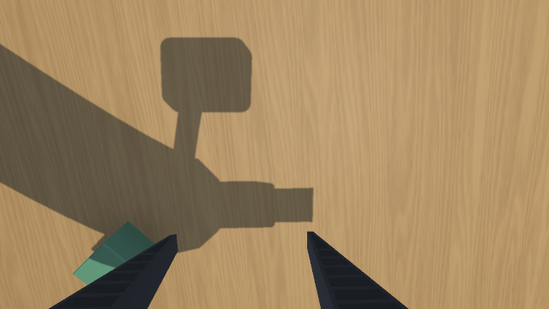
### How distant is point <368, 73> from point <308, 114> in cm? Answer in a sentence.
They're about 5 centimeters apart.

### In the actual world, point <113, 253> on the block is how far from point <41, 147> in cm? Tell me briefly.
Roughly 9.7 centimeters.

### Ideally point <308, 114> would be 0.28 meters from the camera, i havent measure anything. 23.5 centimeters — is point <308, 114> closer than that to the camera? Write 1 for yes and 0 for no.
1

